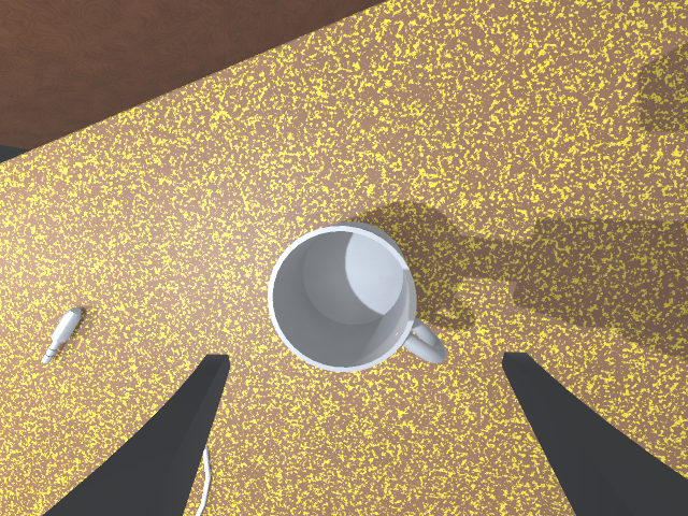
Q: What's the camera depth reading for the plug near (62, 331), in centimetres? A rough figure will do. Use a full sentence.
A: In camera coordinates, the plug near (62, 331) has a depth of 30 cm.
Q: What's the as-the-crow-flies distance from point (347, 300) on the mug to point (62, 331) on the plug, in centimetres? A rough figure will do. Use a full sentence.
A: The 3D distance between point (347, 300) on the mug and point (62, 331) on the plug comes to 25 cm.
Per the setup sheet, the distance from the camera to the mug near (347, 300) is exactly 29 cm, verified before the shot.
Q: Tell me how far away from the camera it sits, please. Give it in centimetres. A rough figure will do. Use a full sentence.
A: The mug near (347, 300) has a depth from the camera of 29 cm.
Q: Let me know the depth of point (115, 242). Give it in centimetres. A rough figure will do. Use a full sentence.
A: Point (115, 242) is at a depth of 31 cm.
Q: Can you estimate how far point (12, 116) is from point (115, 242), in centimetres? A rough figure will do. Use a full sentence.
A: The Euclidean distance from point (115, 242) to point (12, 116) measures 90 cm.
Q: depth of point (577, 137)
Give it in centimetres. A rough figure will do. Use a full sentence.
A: The range from the camera to point (577, 137) is 26 cm.
